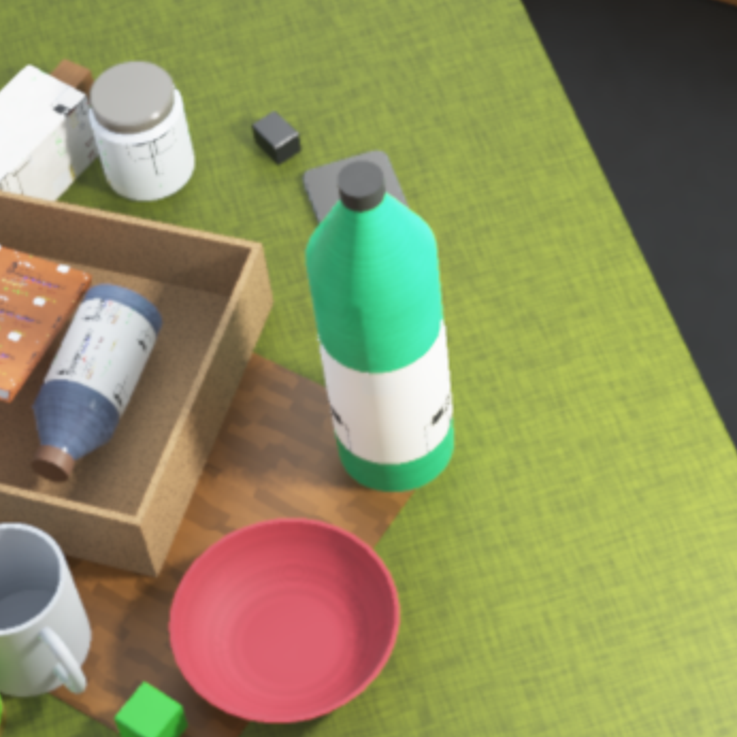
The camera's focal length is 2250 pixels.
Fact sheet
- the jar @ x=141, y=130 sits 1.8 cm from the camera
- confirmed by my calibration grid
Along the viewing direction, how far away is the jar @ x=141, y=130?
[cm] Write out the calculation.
1.8 cm can't be right, so I'll go by the picture.
Real span ≈ 11.1 cm
Endpoints: (124, 65), (157, 197)
Span in pixels = √((157 - 124)² + (197 - 65)²) = 136 px
Depth = focal length · real span / span in pixels = 2250 · 11.1 / 136 = 183.6 cm
